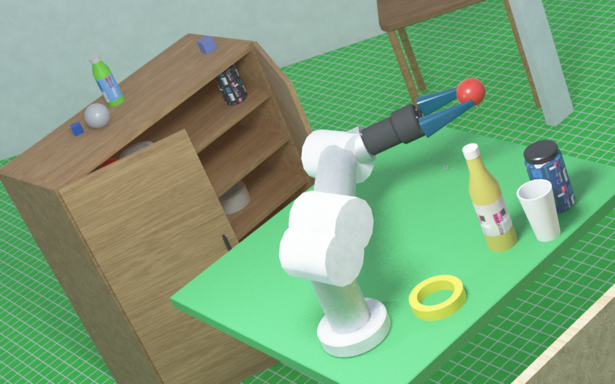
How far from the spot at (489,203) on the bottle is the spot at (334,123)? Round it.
Just about 2.2 m.
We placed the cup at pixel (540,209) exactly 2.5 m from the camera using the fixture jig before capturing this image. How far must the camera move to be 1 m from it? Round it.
It works out to 1.5 m.
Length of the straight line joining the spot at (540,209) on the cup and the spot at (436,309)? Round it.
Straight line: 0.3 m.
